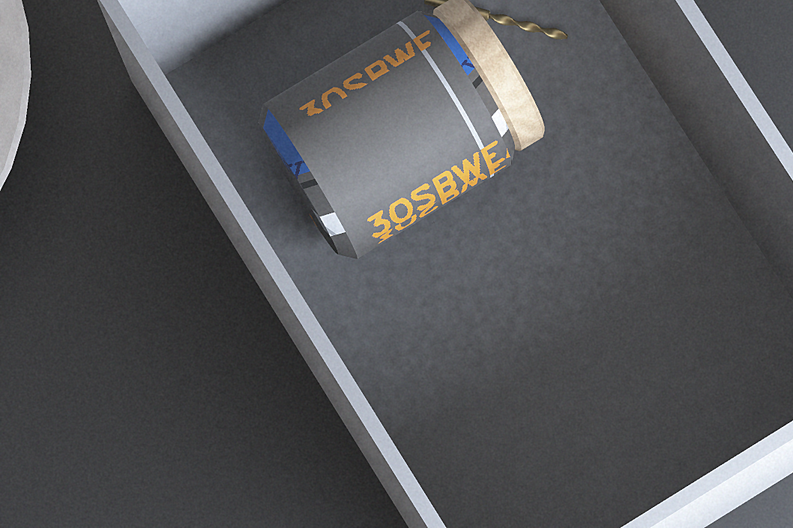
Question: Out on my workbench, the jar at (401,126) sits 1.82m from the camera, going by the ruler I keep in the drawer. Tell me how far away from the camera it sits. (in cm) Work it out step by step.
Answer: Depth ≈ 182.0 cm (given)
No estimate is needed, so the answer is 182.0 cm.
